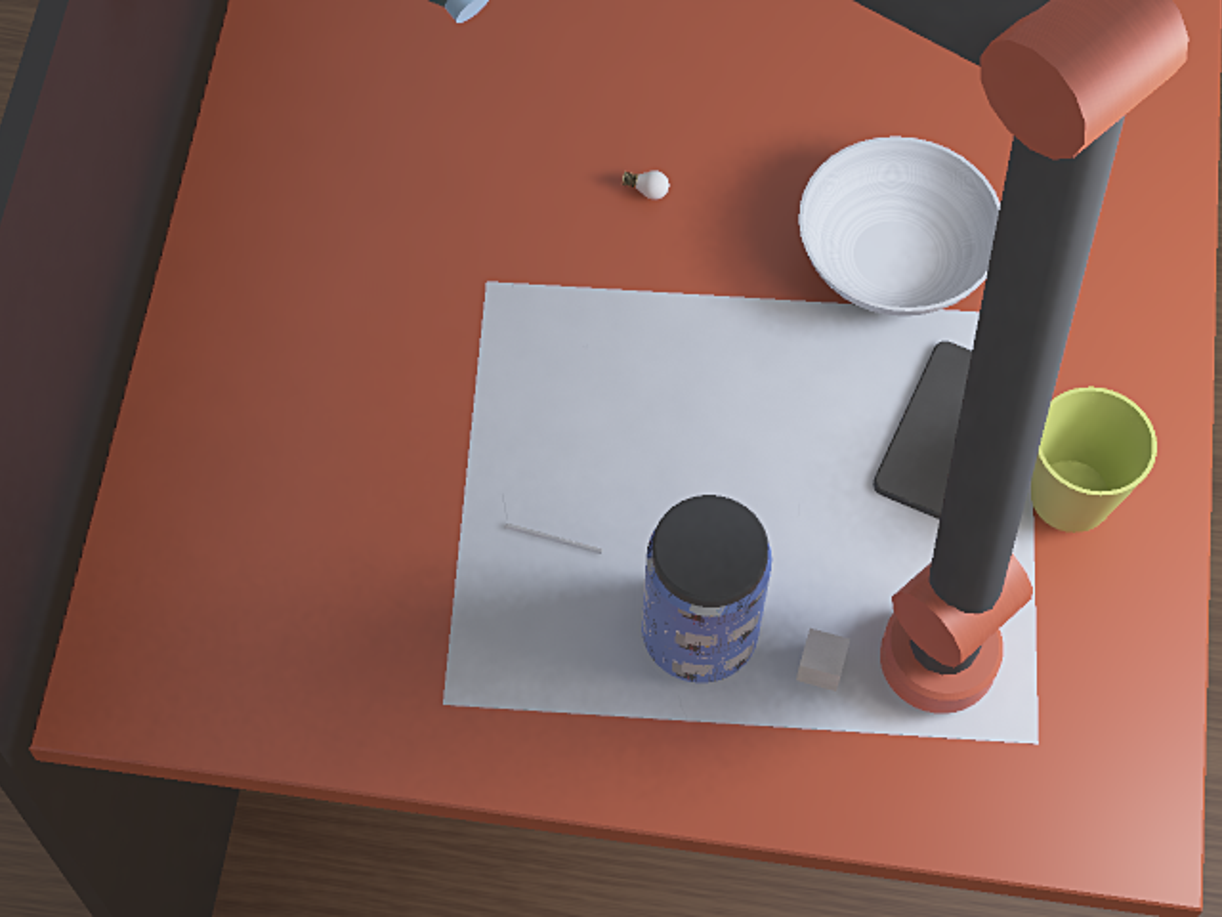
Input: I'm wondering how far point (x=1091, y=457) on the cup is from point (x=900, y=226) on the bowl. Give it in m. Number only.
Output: 0.25
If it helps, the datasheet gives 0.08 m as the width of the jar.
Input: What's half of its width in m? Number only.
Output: 0.04
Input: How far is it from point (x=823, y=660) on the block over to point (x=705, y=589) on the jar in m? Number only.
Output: 0.15
